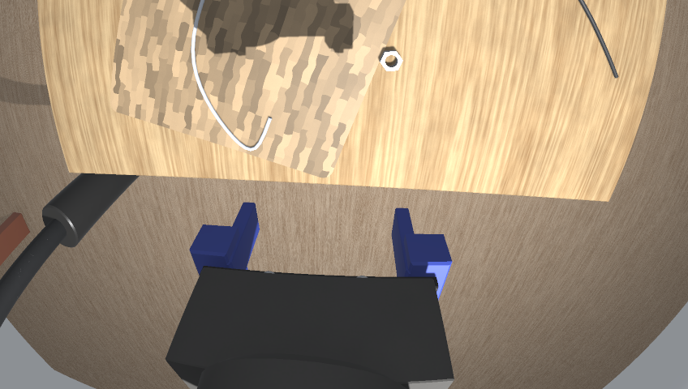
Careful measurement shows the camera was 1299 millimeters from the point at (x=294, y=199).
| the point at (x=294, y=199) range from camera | 1299 millimeters |
